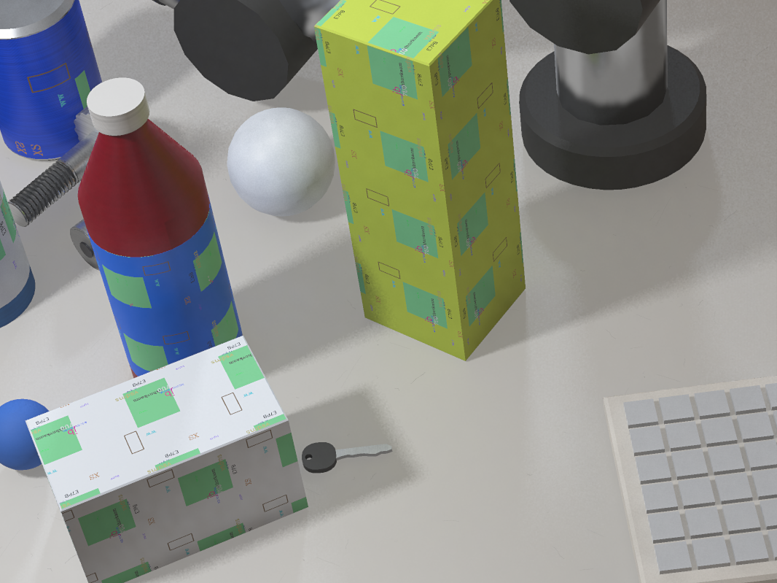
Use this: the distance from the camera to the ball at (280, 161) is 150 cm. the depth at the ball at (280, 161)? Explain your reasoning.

Distance from the camera = 150.0 cm (as stated)
No estimate is needed, so the answer is 150.0 cm.
